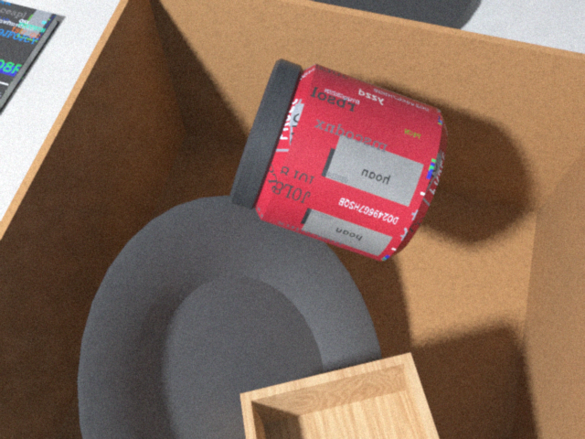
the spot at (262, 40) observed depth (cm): 40.7
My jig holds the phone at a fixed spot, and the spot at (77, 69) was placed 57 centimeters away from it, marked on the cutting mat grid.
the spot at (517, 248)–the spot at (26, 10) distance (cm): 48.1
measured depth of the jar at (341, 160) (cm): 30.3
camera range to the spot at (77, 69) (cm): 57
